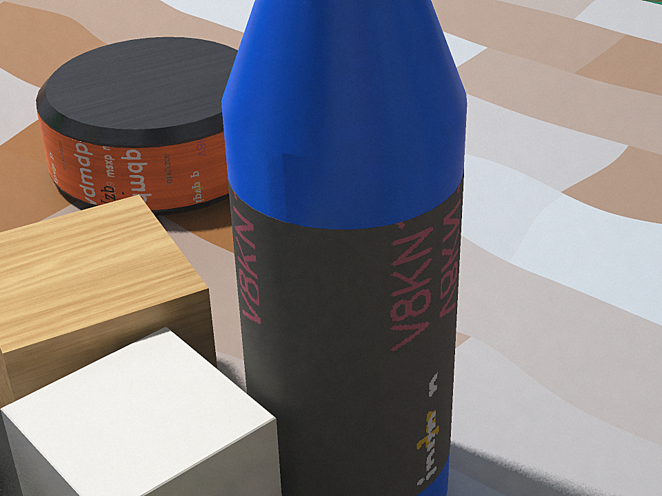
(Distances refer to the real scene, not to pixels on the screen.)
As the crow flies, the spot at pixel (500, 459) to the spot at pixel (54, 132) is 19.7 centimeters.
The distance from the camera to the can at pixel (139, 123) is 38.3 centimeters.
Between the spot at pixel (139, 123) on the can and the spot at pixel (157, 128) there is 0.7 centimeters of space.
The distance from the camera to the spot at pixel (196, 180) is 36.5 centimeters.
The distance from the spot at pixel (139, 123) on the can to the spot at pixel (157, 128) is 0.7 centimeters.
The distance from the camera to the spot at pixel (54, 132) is 36.5 centimeters.
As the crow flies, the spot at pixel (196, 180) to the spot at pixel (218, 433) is 15.2 centimeters.
